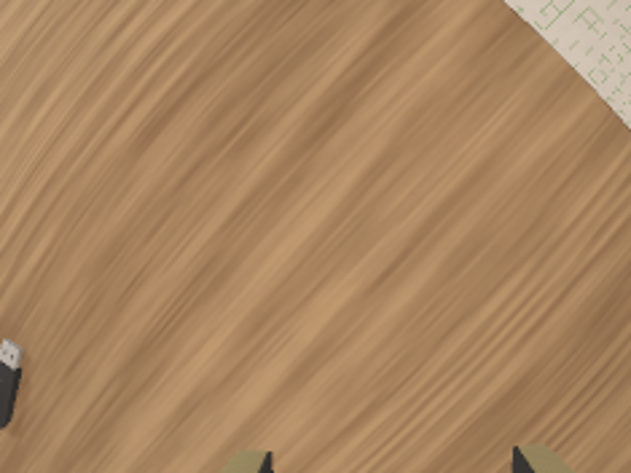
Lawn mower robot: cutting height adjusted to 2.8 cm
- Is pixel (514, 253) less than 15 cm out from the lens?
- No
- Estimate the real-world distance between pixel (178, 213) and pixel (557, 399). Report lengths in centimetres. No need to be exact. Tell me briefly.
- Approximately 19 cm.
